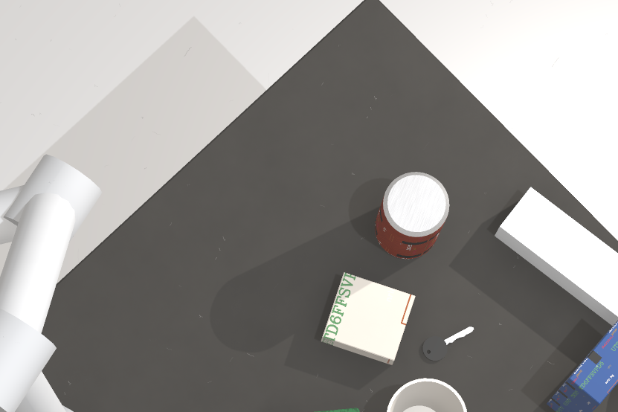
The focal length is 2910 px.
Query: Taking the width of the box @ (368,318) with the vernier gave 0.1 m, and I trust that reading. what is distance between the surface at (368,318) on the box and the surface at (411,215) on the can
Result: 0.17 m
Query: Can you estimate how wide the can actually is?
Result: 0.08 m
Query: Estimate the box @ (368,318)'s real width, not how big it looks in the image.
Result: 0.1 m
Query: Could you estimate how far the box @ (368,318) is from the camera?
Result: 3.88 m
